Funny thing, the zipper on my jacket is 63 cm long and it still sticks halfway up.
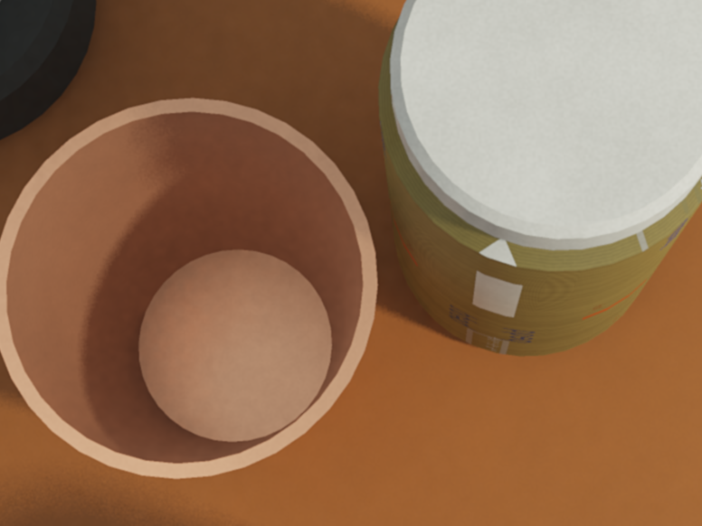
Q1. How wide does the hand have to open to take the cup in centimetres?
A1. 8.1 cm

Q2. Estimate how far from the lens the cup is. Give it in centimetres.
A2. 46.8 cm

